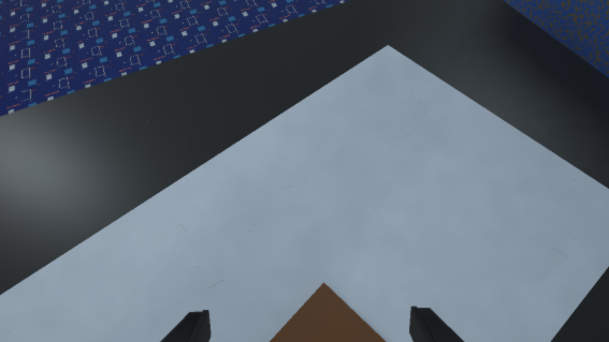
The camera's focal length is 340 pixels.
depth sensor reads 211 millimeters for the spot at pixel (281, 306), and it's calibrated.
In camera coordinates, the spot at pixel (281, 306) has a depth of 211 millimeters.
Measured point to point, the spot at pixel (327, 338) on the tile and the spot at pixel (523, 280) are 129 millimeters apart.
